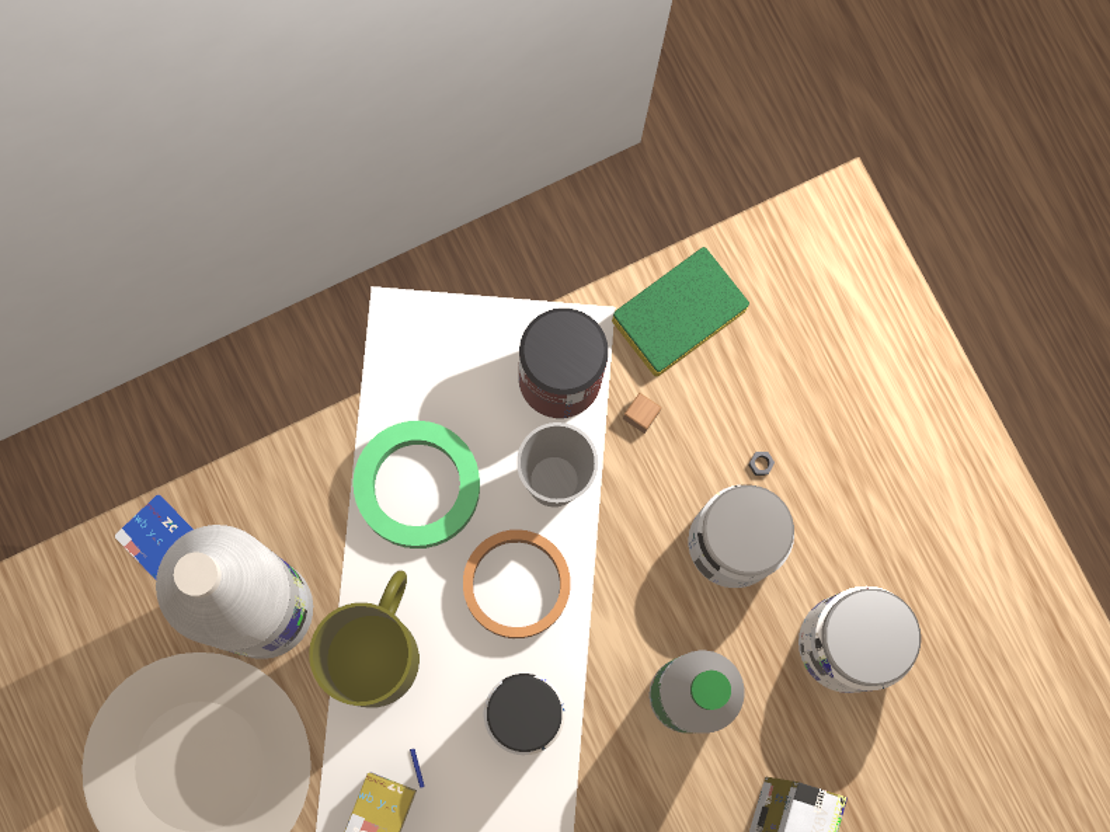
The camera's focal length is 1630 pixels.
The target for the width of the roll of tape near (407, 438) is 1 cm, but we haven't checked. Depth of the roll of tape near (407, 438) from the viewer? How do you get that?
Actual size ≈ 10.9 cm
Endpoints: (354, 484), (479, 484)
Size in pixels = 479 - 354 = 125 px
Distance from the camera = focal length * actual size / size in pixels = 1630 * 10.9 / 125 = 142.1 cm
